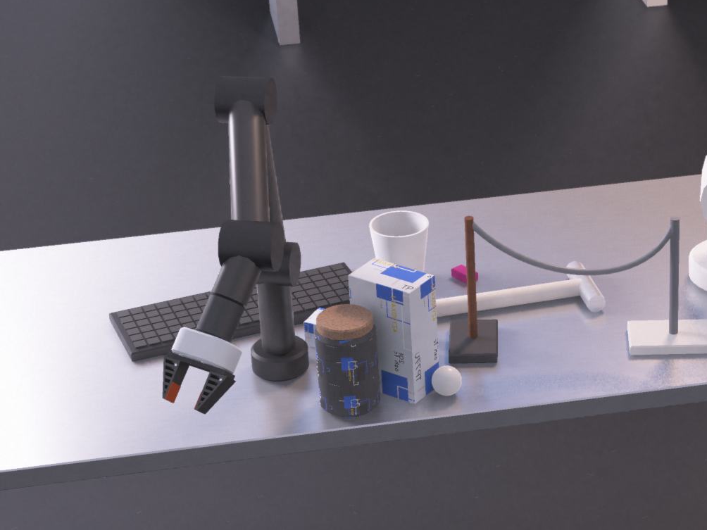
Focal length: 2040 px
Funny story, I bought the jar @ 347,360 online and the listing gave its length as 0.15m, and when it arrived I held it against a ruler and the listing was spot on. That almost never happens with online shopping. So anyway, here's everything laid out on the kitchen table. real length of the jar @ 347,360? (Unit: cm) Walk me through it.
True span ≈ 15.0 cm (given)
No estimate is needed, so the answer is 15.0 cm.
